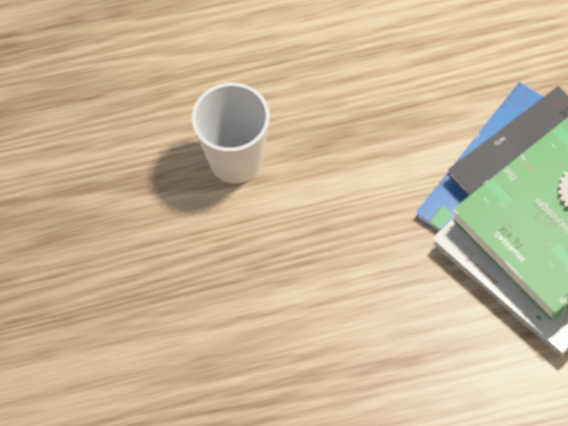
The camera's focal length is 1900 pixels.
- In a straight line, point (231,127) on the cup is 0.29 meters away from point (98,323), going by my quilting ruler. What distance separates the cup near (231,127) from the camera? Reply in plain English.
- That's 2.32 meters.
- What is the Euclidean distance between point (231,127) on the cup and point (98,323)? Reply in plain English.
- Straight line: 0.29 meters.
